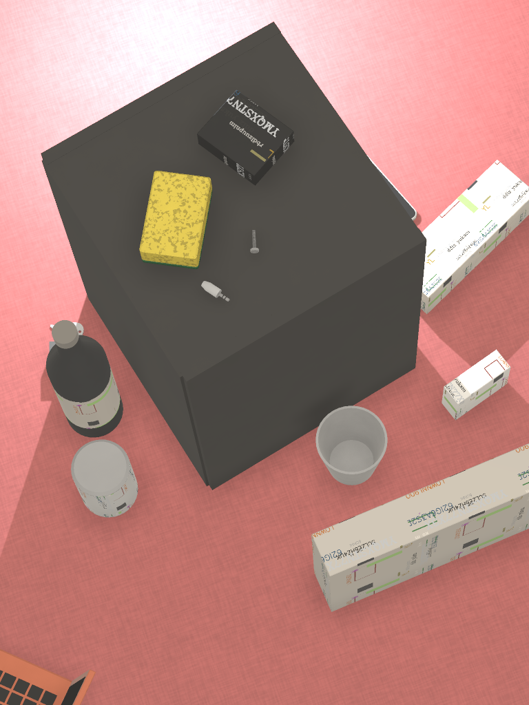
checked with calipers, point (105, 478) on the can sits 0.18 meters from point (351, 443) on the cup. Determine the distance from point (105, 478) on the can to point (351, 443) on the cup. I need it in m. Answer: 0.18 meters
